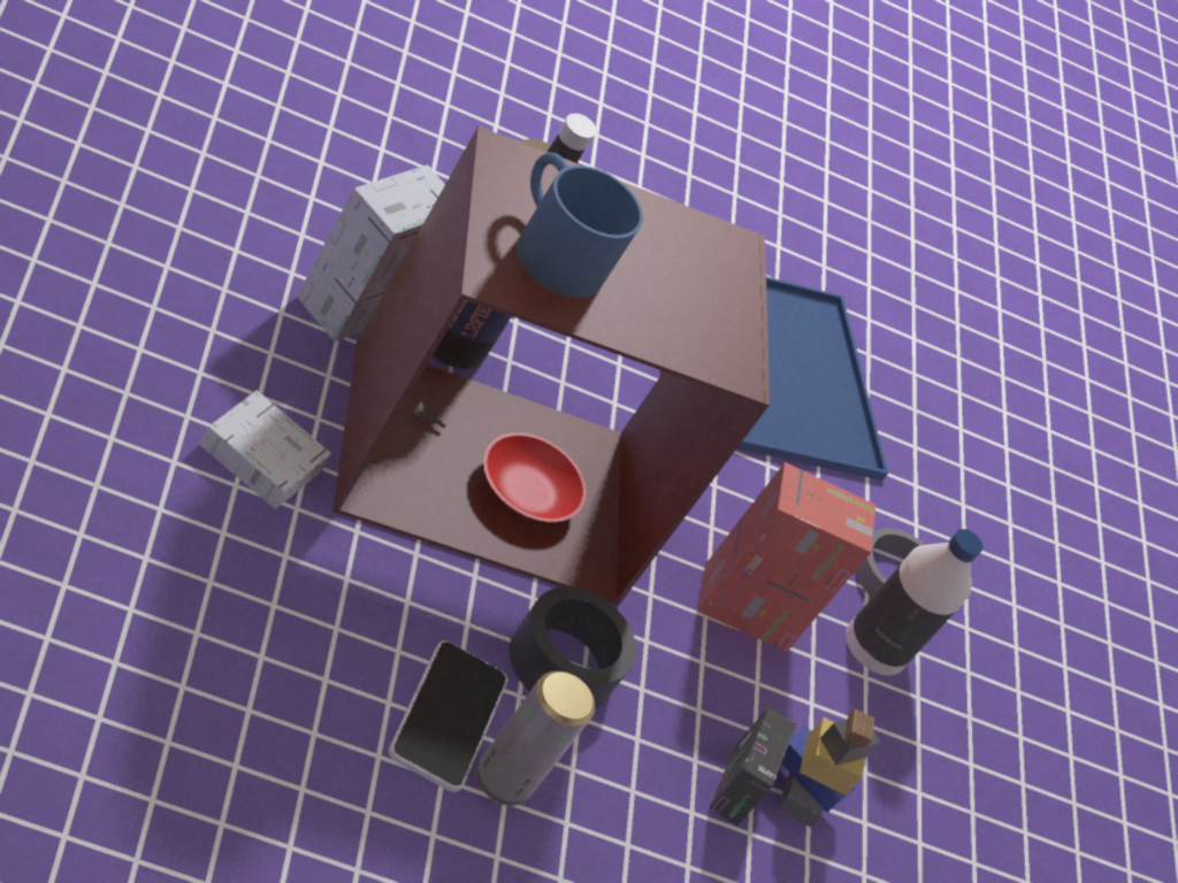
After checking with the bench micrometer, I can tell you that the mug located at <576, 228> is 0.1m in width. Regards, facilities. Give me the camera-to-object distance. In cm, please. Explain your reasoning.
Physical size = 10.0 cm (given)
Edges: (533, 214), (626, 248)
Size in pixels = √((626 - 533)² + (248 - 214)²) = 99 px
Focal length ≈ 2460 px
Distance from the camera = focal length × physical size / size in pixels = 2460 × 10.0 / 99 = 248.5 cm
